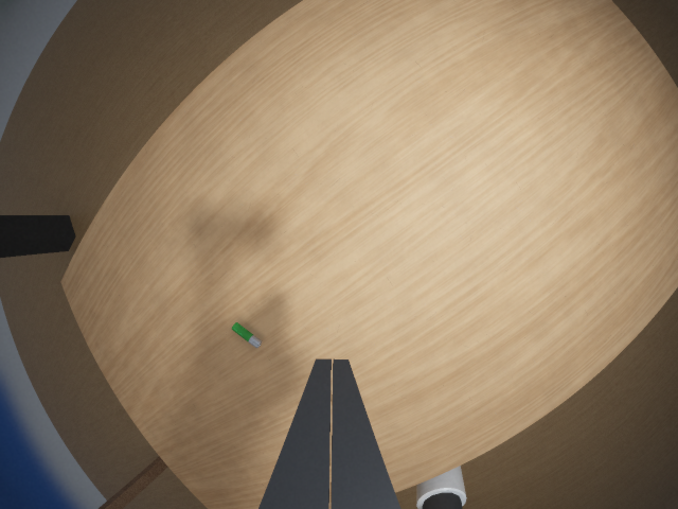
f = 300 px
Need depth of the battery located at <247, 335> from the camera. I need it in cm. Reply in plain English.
The distance between the lens and the battery located at <247, 335> is 42.3 cm.

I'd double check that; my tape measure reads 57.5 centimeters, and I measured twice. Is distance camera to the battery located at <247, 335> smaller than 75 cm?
Yep.

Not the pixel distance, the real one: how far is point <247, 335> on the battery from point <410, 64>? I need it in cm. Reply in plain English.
The distance from point <247, 335> on the battery to point <410, 64> is 63.1 cm.

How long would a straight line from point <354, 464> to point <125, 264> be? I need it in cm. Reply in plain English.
The direct distance between point <354, 464> and point <125, 264> works out to 80.4 cm.

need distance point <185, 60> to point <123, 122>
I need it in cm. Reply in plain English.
Going straight from point <185, 60> to point <123, 122> covers 79.6 cm.

